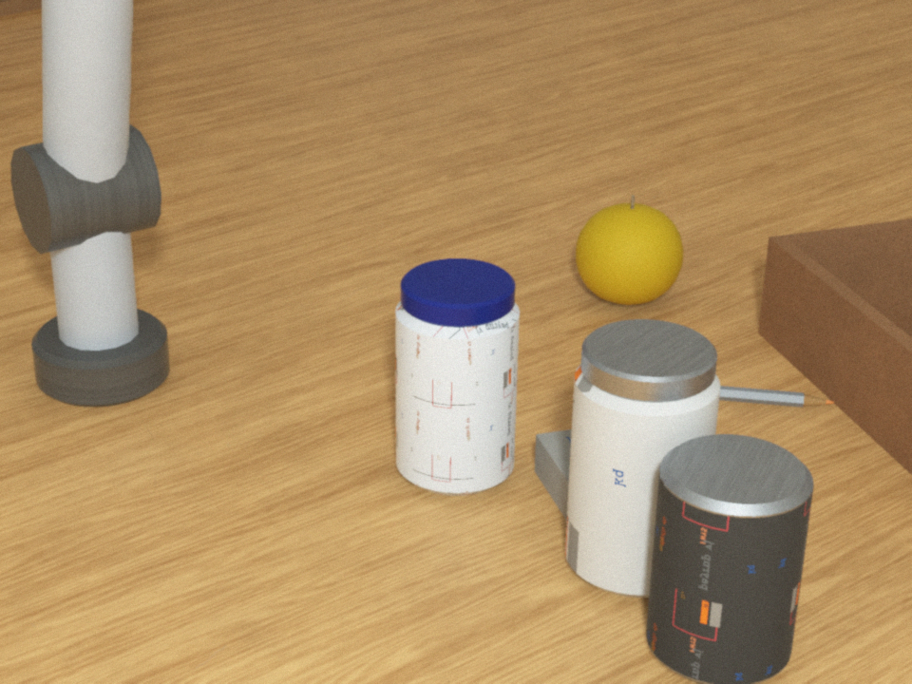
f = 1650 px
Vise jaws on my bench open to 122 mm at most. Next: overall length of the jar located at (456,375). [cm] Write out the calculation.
Depth ≈ 99.1 cm
Edge pixels: (457, 258), (457, 495)
Size in pixels = 495 - 258 = 237 px
Actual size = depth * size in pixels / focal length = 99.1 * 237 / 1650 = 14.2 cm
